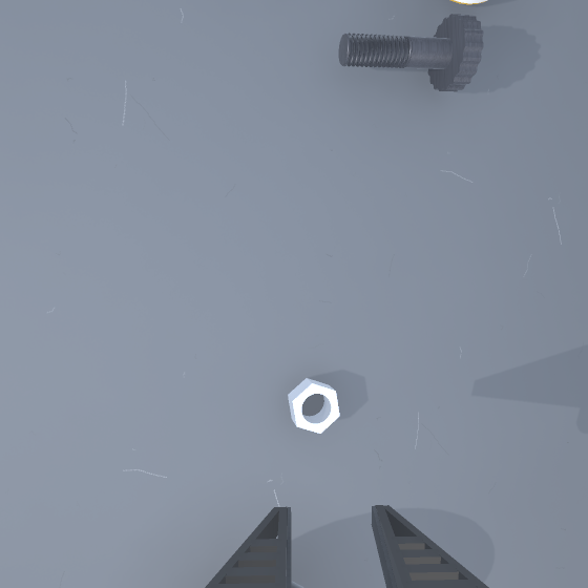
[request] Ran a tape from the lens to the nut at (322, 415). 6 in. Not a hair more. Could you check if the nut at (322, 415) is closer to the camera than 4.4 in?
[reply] no
